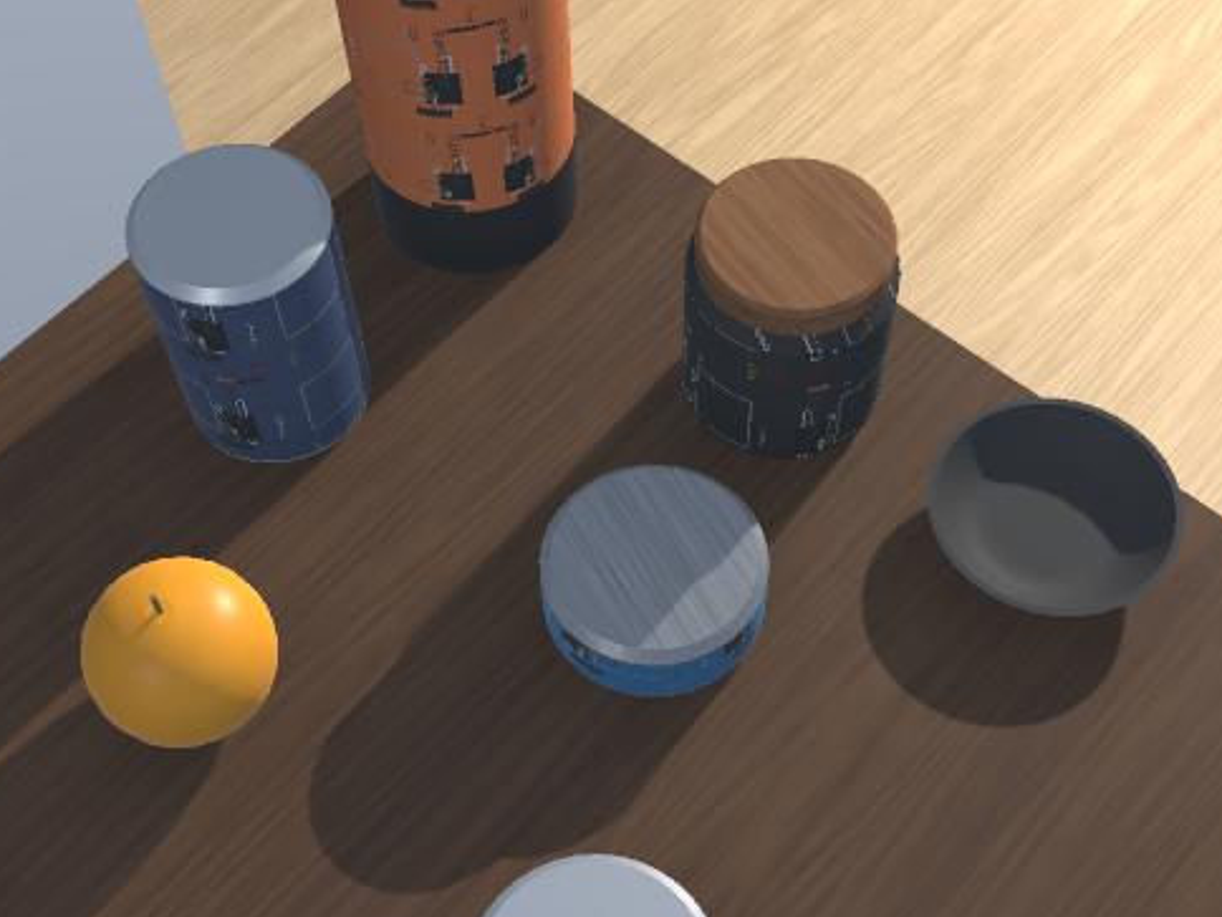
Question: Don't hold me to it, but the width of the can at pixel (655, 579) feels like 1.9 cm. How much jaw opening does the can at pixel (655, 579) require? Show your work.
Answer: Depth ~ 67.1 cm
Edges: (541, 581), (766, 581)
Apparent span = 766 - 541 = 225 px
Focal length ~ 1830 px
True span = depth * apparent span / focal length = 67.1 * 225 / 1830 = 8.2 cm
